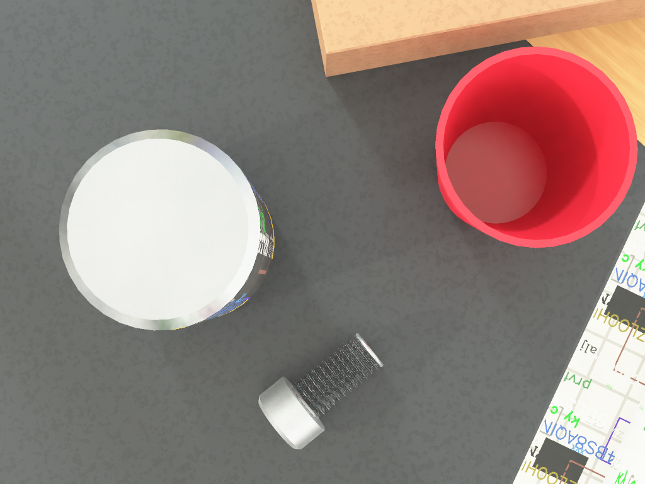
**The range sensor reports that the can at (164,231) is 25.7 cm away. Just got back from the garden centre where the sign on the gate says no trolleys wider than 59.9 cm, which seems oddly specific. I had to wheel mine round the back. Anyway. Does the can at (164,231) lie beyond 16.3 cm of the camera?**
yes

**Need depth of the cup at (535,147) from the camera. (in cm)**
33.8

